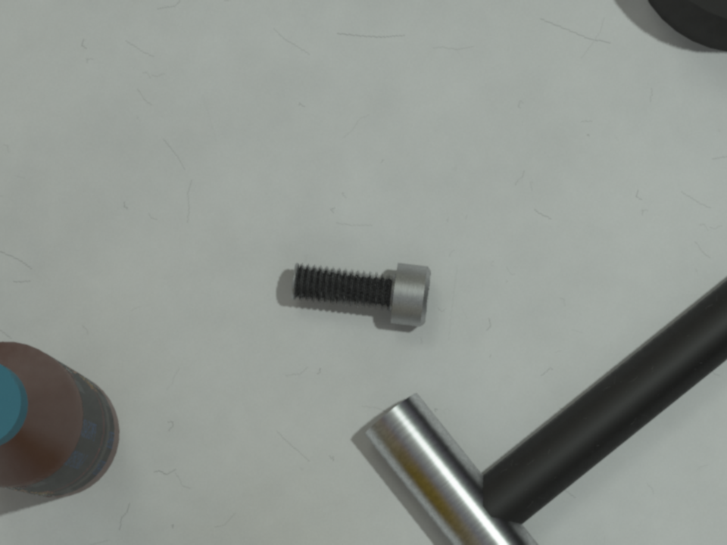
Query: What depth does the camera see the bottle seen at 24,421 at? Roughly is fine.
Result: Somewhere near 75 centimetres.
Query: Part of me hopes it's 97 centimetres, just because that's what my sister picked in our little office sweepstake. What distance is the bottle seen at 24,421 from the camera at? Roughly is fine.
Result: The bottle seen at 24,421 sits about 75 centimetres away.
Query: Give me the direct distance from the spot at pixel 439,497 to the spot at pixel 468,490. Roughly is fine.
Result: About 1 centimetre.
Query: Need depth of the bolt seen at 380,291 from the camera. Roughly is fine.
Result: Maybe 87 centimetres.
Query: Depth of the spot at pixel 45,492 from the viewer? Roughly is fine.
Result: It's 84 centimetres away.
